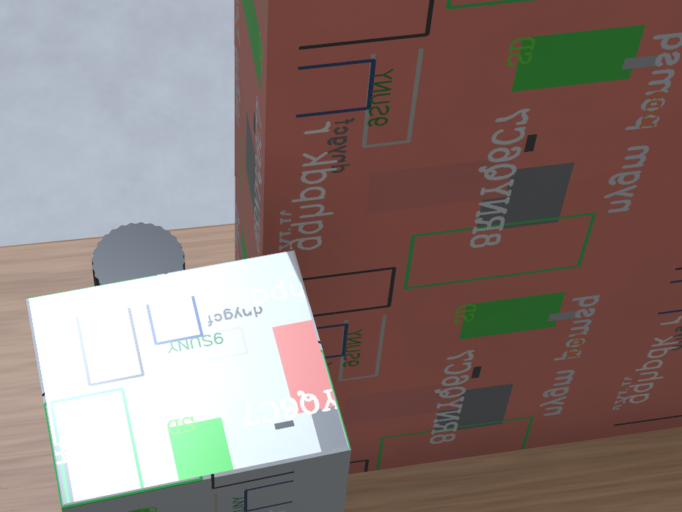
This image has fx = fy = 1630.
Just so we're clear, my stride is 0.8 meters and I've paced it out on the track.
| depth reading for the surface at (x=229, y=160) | 1.812 meters. |
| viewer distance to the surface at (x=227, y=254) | 0.713 meters. |
